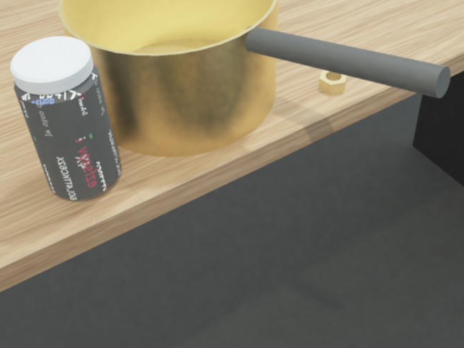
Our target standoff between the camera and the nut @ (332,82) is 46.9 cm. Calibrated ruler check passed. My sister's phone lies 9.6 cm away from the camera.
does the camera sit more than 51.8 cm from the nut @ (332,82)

yes

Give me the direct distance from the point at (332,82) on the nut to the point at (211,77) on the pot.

Somewhere around 15.6 cm.

